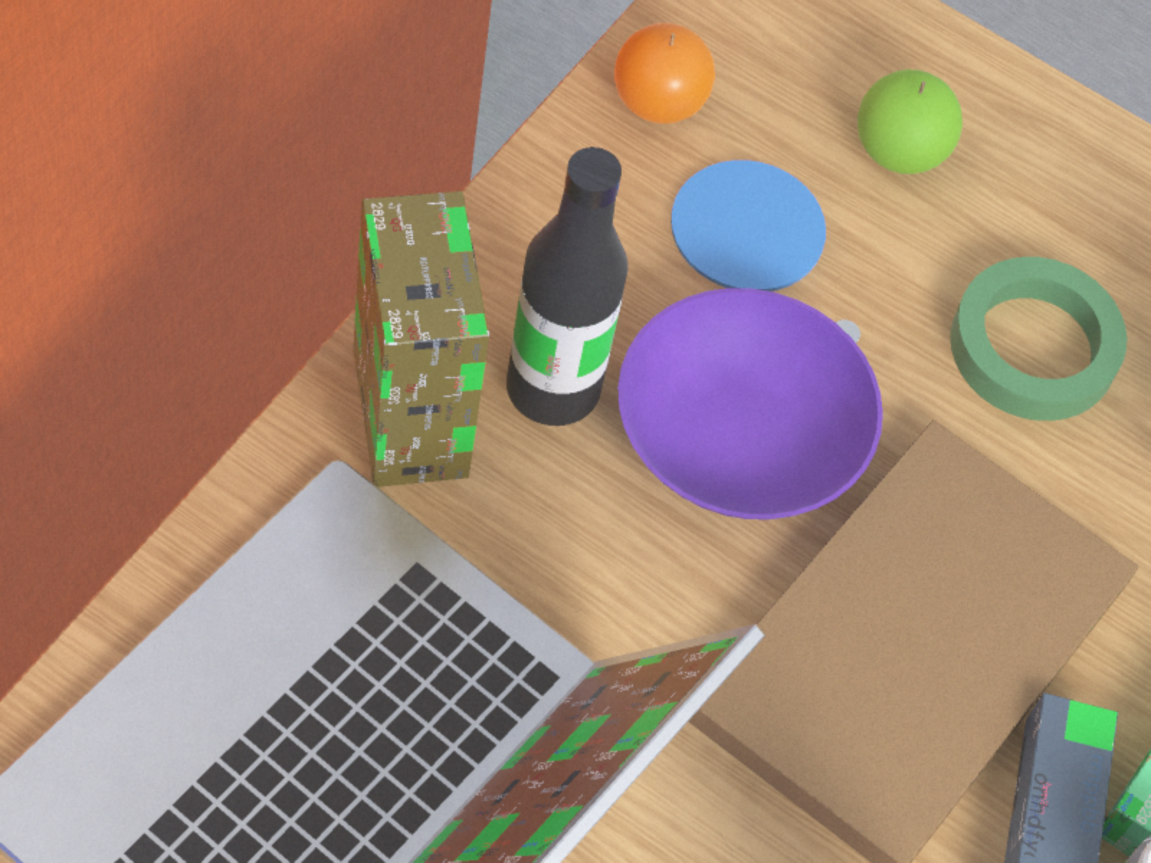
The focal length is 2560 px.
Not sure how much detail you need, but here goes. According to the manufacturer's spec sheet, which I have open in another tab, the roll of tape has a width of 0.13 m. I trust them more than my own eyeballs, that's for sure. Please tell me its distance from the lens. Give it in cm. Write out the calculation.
Real size ~ 13.0 cm (your figure)
Edge pixels: (962, 301), (1113, 377)
Size in pixels = sqrt((1113 - 962)**2 + (377 - 301)**2) = 169 px
Distance = focal length * real size / size in pixels = 2560 * 13.0 / 169 = 196.9 cm
